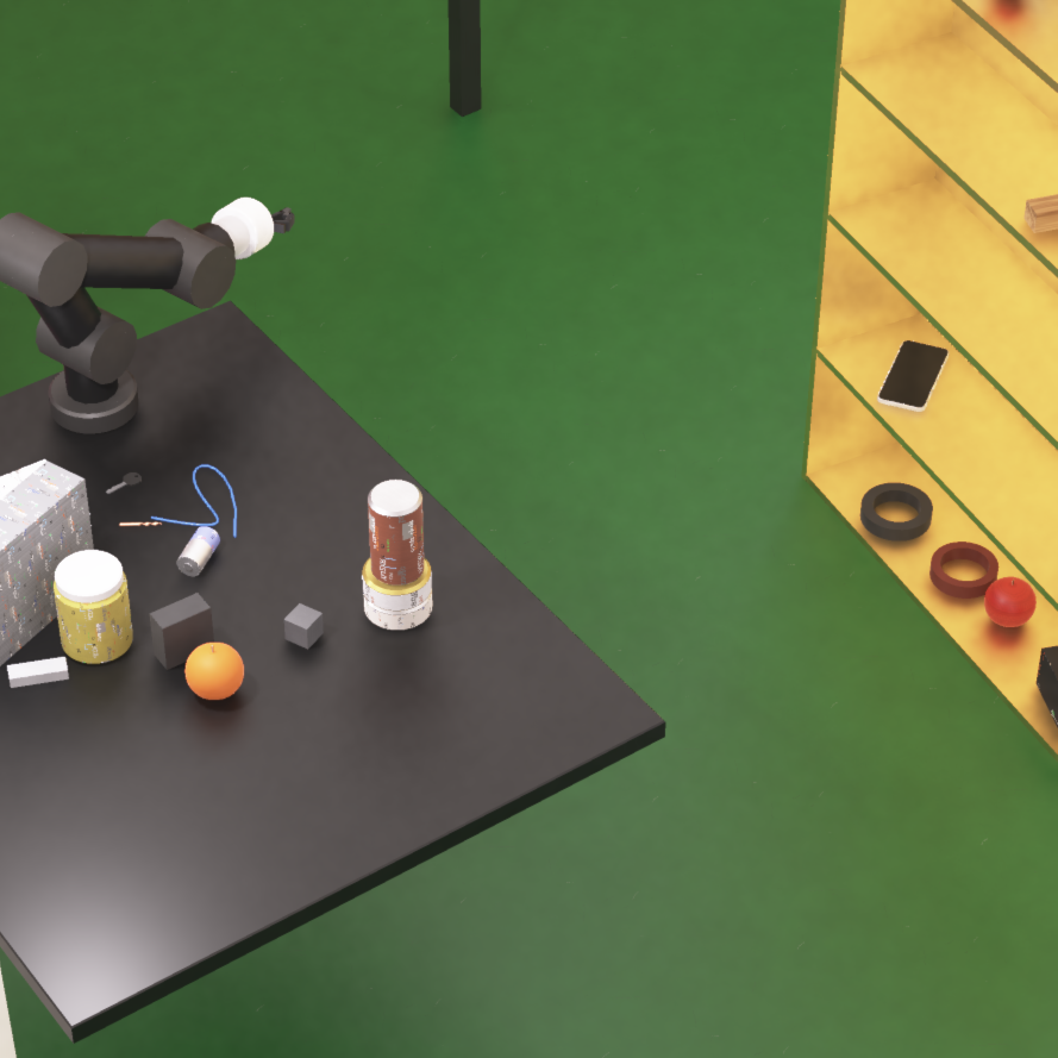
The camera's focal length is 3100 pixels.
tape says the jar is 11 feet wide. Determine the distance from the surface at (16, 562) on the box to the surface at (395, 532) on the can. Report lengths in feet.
1.5 feet

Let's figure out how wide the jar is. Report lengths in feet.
11 feet can't be right. It looks like about 0.3 feet.

